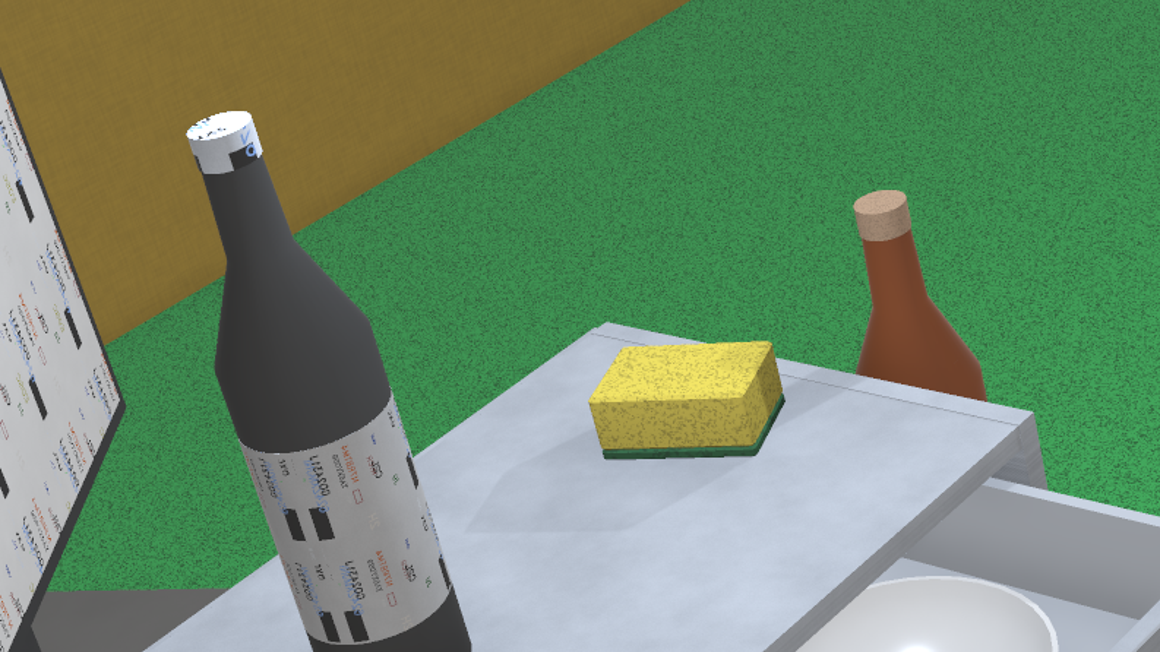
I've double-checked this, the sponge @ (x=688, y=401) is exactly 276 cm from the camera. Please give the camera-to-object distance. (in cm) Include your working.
Depth = 276.0 cm (from the question)
No estimate is needed, so the answer is 276.0 cm.
